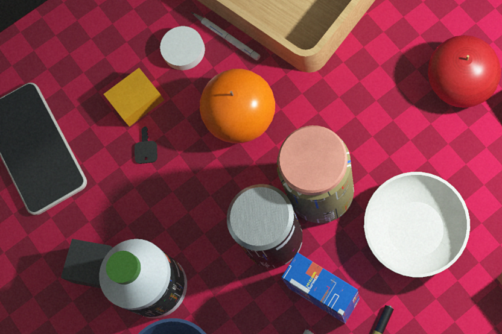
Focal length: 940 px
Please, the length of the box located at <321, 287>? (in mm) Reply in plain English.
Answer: I make the box located at <321, 287> about 78 mm.
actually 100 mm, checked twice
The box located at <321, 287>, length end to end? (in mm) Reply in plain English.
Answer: 100 mm end to end.
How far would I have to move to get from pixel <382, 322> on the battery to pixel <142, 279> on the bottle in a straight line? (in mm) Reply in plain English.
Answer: It comes to 331 mm.
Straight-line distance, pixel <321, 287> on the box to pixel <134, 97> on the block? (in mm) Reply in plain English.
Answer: Straight line: 409 mm.
